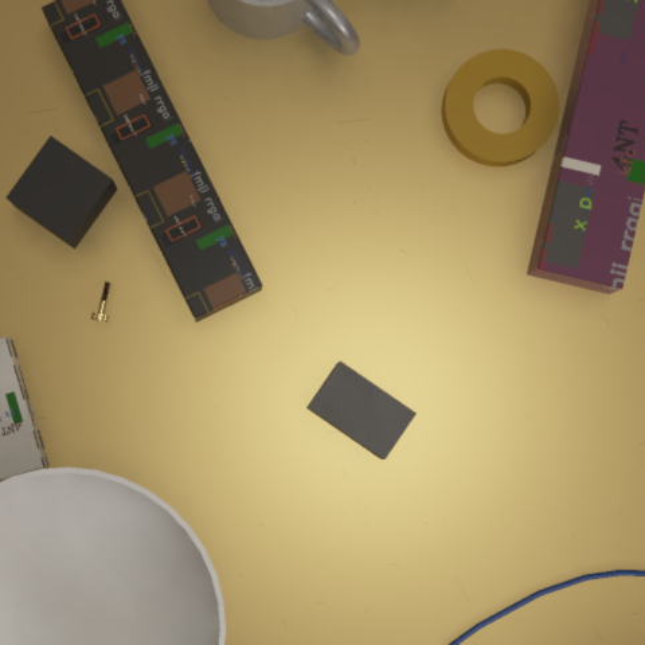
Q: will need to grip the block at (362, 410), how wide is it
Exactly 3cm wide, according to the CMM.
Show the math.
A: Actual span ≈ 3.0 cm (your figure)
So the width is 3.0 cm.
